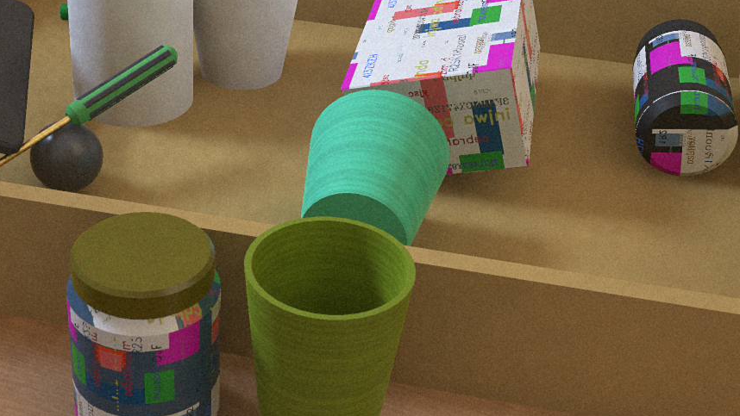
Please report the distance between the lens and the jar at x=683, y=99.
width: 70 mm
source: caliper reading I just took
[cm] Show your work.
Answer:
Actual size: about 7.0 cm (from the question)
Edges: (635, 106), (730, 88)
Size in pixels = sqrt((730 - 635)^2 + (106 - 88)^2) = 97 px
Focal length: about 1210 px
Depth = focal length * actual size / size in pixels = 1210 * 7.0 / 97 = 87.3 cm
